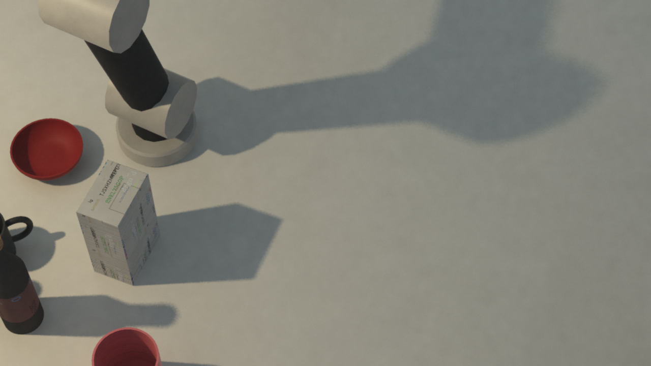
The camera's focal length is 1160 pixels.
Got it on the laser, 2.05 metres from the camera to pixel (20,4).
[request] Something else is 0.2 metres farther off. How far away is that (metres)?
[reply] 2.25 metres
